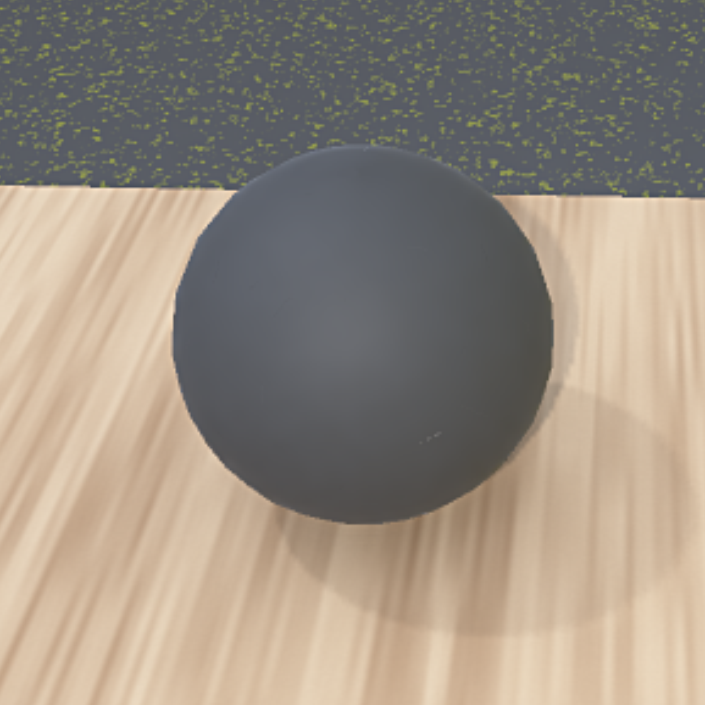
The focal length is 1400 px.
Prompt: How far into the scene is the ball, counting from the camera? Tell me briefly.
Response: Relative to the camera, the ball sits at a depth of 18.4 centimeters.

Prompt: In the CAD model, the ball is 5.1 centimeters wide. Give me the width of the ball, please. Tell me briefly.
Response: The ball has a width of 5.1 centimeters.

